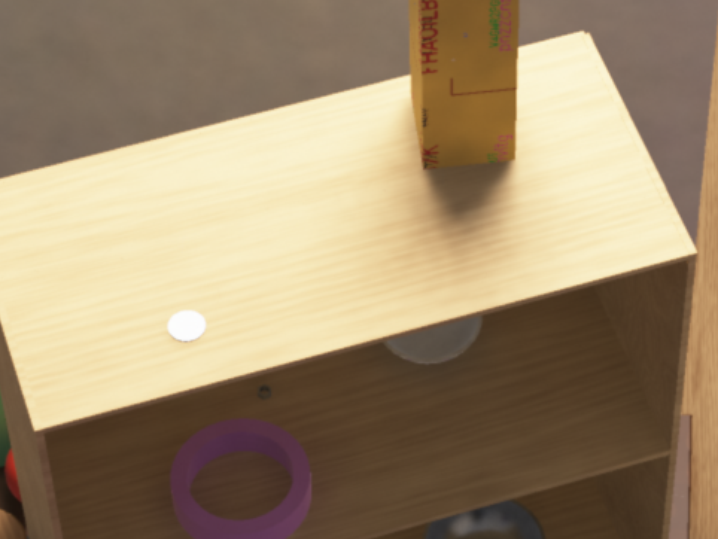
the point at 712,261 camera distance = 3.5 metres
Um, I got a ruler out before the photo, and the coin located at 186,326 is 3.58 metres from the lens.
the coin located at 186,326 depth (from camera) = 3.58 metres
